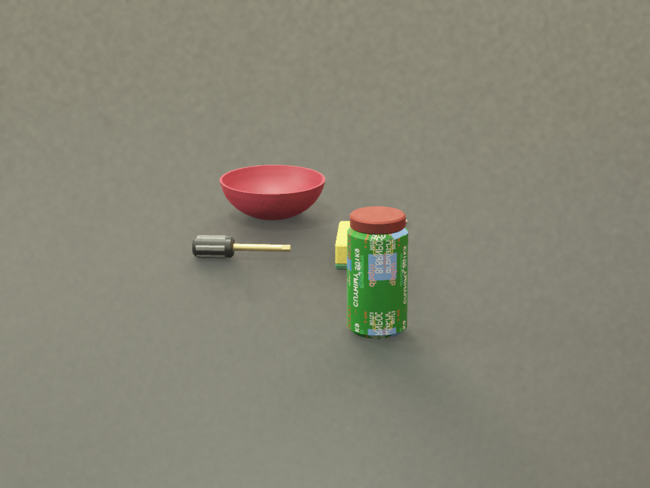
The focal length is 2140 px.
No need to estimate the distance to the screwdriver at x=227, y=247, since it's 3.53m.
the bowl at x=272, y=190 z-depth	3.85m
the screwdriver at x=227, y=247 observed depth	3.53m
